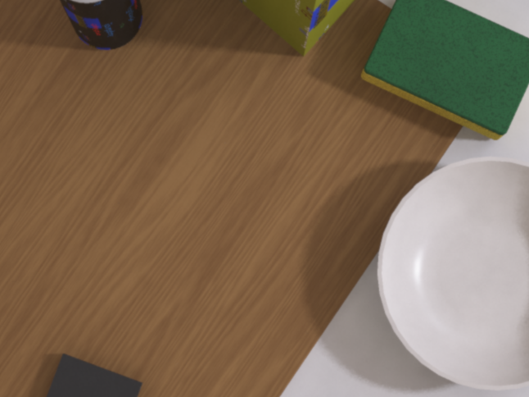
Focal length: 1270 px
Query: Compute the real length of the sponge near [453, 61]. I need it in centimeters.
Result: ~11.2 centimetres
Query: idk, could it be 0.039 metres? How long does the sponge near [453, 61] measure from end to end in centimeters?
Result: ~11.2 centimetres
